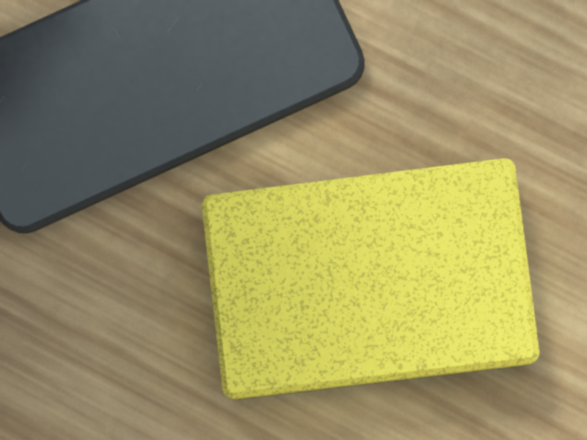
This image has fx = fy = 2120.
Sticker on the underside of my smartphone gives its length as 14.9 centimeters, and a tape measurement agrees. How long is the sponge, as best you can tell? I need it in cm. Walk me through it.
Distance from the camera ≈ 73.2 cm
Edge pixels: (212, 299), (526, 260)
Size in pixels = √((526 - 212)² + (299 - 260)²) = 316 px
True size = distance from the camera · size in pixels / focal length = 73.2 · 316 / 2120 = 10.9 cm
